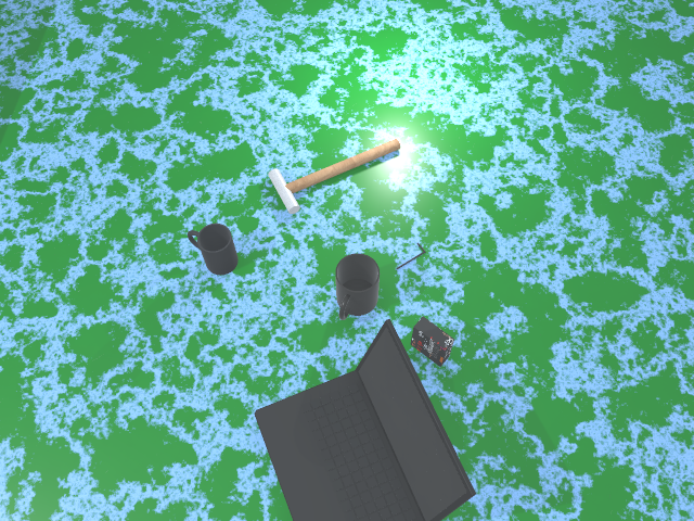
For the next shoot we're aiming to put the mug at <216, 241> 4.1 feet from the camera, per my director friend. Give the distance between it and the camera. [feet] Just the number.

4.8

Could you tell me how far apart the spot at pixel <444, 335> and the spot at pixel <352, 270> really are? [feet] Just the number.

0.8

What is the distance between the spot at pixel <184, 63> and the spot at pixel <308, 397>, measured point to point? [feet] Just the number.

3

